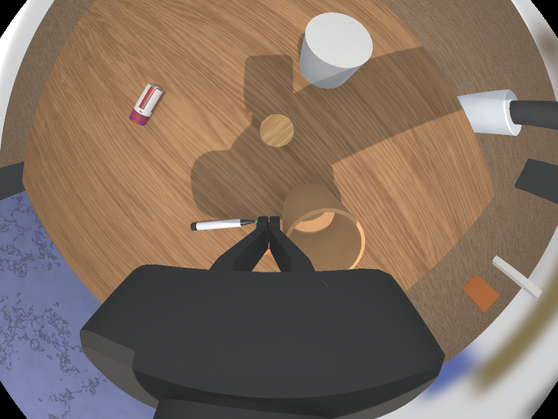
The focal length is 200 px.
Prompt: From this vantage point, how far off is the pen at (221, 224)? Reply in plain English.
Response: The pen at (221, 224) sits about 0.244 m away.

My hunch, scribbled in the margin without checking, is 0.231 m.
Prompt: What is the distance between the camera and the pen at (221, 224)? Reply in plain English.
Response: Its depth is about 0.244 m.

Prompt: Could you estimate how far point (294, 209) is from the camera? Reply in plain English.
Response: 0.173 m from the camera.

